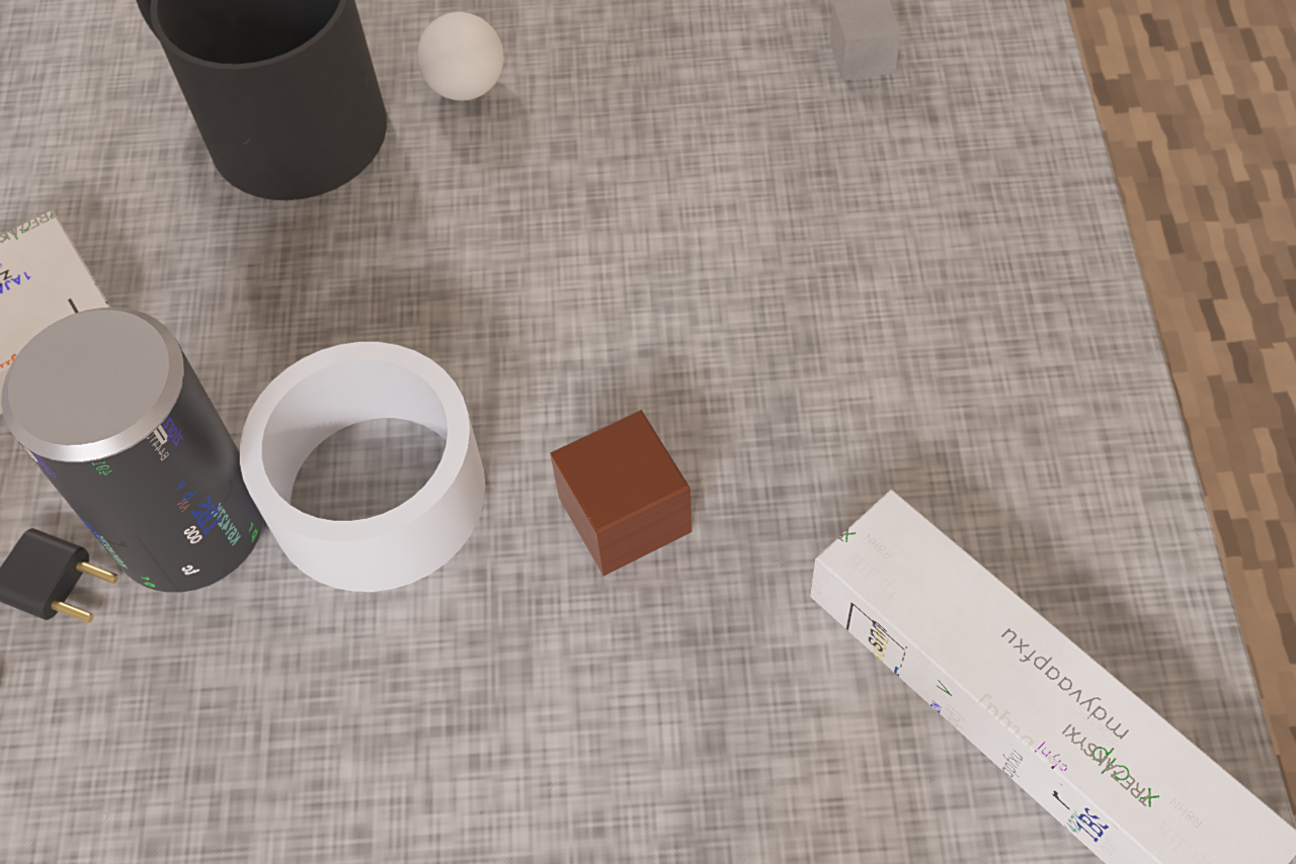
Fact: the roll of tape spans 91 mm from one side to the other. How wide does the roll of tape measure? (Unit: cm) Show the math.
Physical size = 9.1 cm (as stated)
So the width is 9.1 cm.
